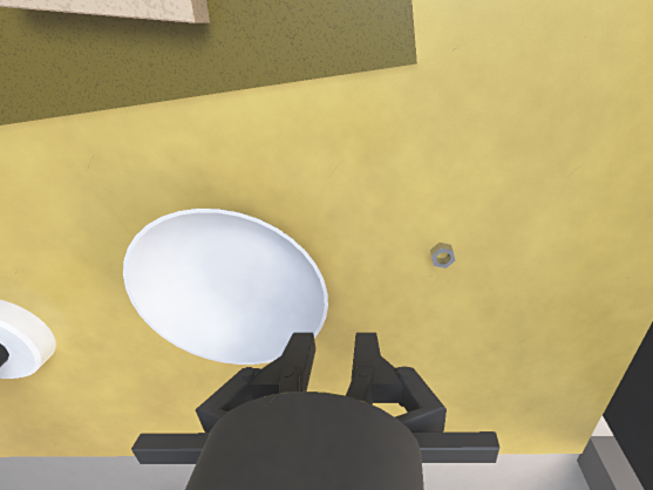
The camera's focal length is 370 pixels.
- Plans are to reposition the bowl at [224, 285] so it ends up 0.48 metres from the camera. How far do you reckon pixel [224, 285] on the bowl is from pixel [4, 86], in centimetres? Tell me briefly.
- Measured in 3D, the distance from pixel [224, 285] on the bowl to pixel [4, 86] is 20.3 centimeters.
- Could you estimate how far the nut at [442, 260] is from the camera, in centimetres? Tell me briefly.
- Measured from the camera, the nut at [442, 260] is 31.3 centimeters away.
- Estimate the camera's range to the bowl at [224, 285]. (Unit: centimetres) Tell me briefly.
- The camera sees the bowl at [224, 285] at a depth of 35.8 centimeters.
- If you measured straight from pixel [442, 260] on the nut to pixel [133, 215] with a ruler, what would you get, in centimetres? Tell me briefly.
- Between pixel [442, 260] on the nut and pixel [133, 215], the distance is 26.4 centimeters.
